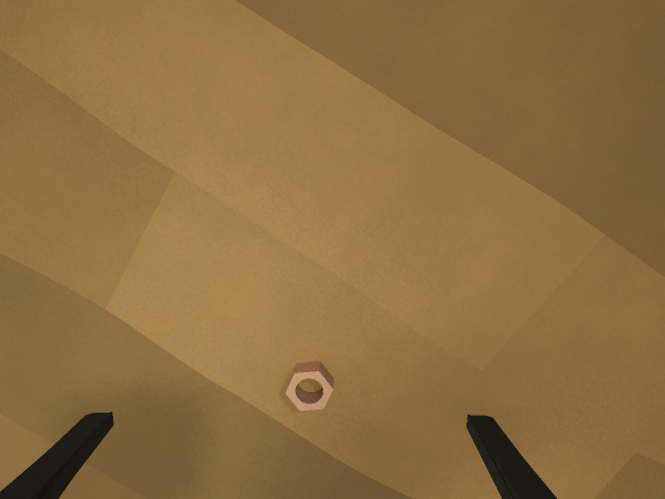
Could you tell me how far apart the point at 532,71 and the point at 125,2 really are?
0.111m
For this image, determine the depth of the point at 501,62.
0.12m
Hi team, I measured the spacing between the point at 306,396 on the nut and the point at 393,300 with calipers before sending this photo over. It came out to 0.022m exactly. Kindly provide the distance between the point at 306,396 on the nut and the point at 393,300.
0.022m
